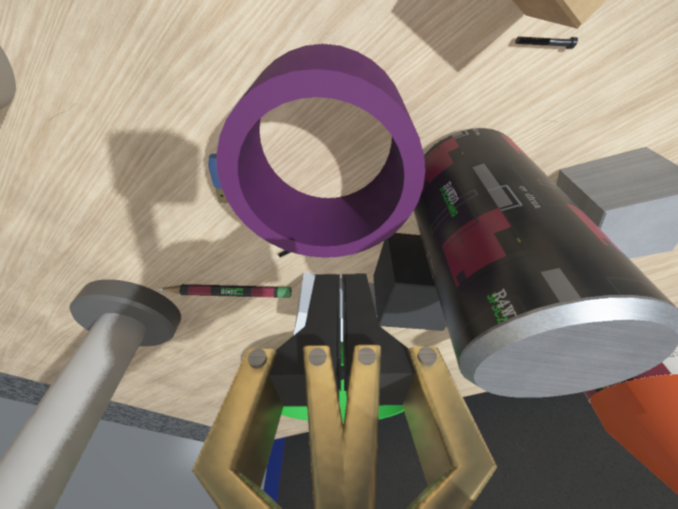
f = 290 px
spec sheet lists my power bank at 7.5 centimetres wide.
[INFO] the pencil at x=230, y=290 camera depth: 25.5 centimetres
